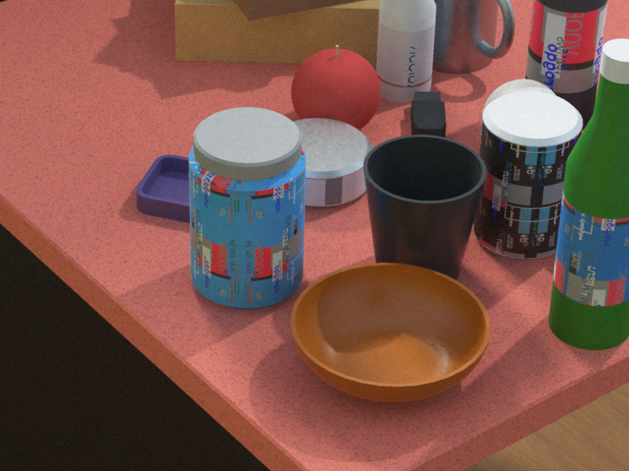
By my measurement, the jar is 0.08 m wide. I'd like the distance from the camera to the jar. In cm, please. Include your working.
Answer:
Physical size = 8.0 cm (from the question)
Opposite edges: (190, 208), (304, 208)
Size in pixels = 304 - 190 = 114 px
Focal length ≈ 2030 px
Depth = focal length × physical size / size in pixels = 2030 × 8.0 / 114 = 142.5 cm
